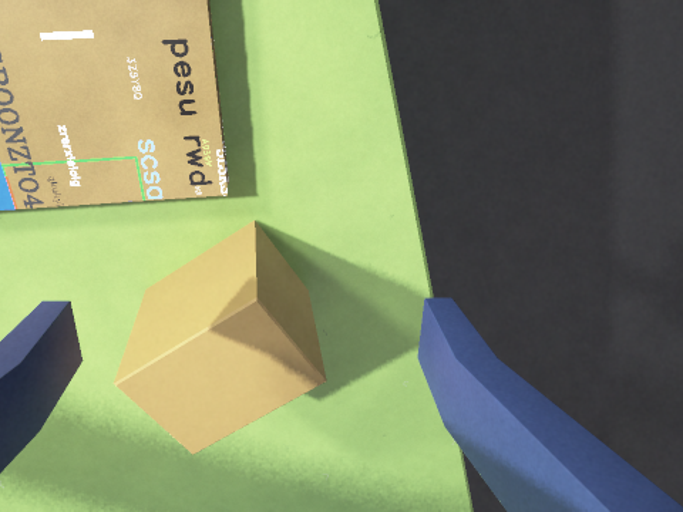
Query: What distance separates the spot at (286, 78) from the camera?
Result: 207 millimetres
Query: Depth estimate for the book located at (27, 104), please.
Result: 181 millimetres
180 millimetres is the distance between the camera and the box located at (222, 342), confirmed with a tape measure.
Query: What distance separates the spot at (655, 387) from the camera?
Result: 1410 millimetres
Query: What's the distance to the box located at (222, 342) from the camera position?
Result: 180 millimetres
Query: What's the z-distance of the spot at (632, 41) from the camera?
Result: 971 millimetres
